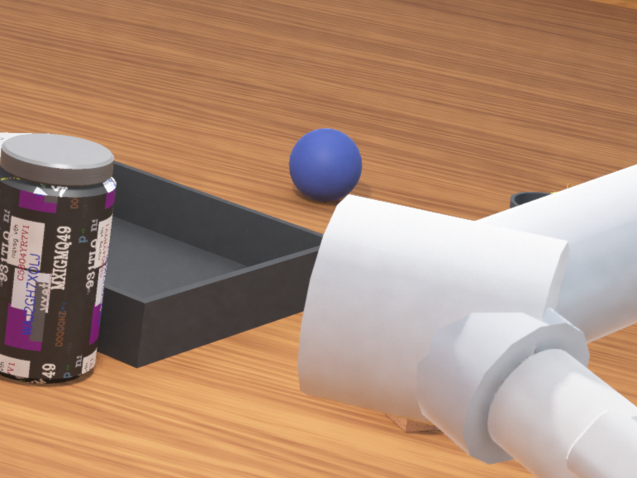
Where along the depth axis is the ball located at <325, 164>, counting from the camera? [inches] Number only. 70
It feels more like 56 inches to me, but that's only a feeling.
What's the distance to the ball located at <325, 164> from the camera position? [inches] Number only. 70
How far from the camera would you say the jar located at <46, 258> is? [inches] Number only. 51
